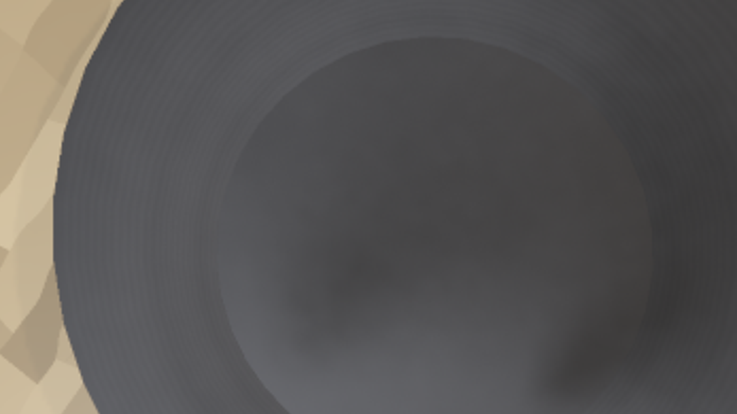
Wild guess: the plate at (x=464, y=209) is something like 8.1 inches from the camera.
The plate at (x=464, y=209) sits 6.8 inches from the camera.
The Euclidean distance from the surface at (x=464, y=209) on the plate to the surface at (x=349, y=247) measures 1.6 inches.
